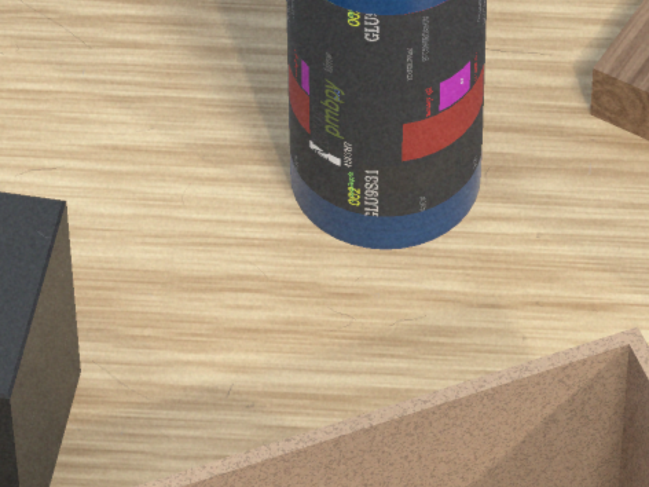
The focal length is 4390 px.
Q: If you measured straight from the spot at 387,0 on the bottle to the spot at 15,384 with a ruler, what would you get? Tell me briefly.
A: It's about 145 millimeters.
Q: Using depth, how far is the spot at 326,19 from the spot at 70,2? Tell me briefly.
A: Close to 150 millimeters.
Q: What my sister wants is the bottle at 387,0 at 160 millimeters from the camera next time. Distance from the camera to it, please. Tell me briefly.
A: I'd say 1171 millimeters.
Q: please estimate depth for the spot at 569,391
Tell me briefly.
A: Approximately 1087 millimeters.
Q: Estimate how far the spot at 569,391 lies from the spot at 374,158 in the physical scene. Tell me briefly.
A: That's roughly 155 millimeters.
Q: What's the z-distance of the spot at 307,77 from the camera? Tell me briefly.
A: 1212 millimeters or so.
